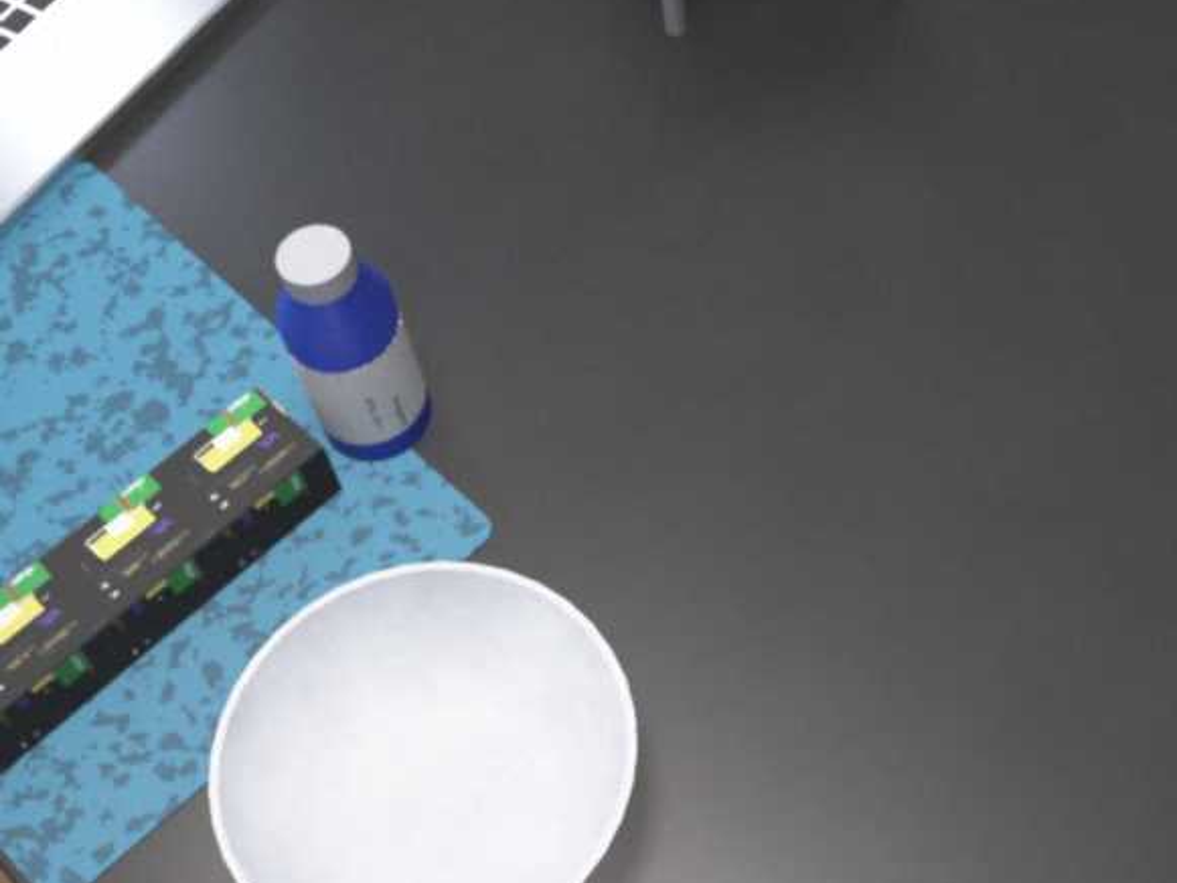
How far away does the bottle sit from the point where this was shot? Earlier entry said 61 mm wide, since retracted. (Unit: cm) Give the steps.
Physical span: about 4.9 cm
Edges: (293, 366), (401, 320)
Span in pixels = sqrt((401 - 293)^2 + (366 - 320)^2) = 117 px
Focal length: about 1800 px
Distance = focal length * physical span / span in pixels = 1800 * 4.9 / 117 = 75.4 cm
